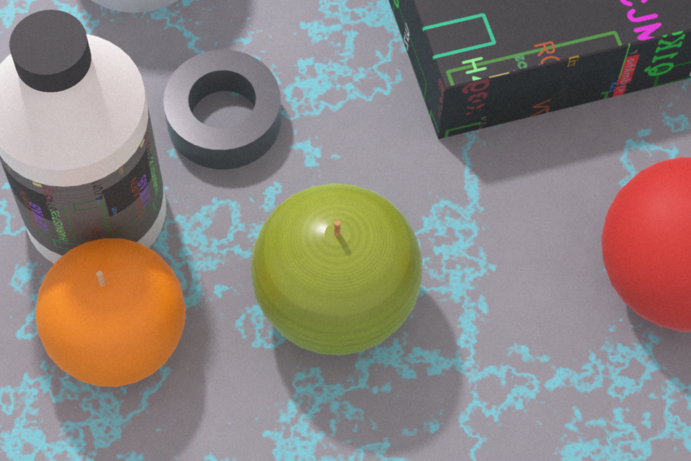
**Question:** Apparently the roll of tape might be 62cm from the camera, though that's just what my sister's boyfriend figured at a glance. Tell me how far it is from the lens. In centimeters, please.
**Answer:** about 75cm

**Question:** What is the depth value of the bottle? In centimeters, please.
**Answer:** about 62.2cm

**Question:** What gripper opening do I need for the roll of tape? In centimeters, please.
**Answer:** about 5.5cm

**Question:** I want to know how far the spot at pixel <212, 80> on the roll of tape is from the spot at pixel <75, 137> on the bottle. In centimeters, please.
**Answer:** about 13.9cm

